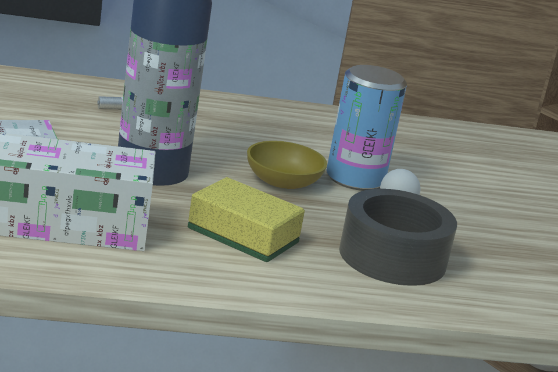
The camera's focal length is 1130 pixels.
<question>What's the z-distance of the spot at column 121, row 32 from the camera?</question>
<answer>423.7 centimetres</answer>
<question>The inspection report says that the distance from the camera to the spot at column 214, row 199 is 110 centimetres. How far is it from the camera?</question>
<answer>110 centimetres</answer>
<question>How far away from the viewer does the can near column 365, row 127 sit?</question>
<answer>123 centimetres</answer>
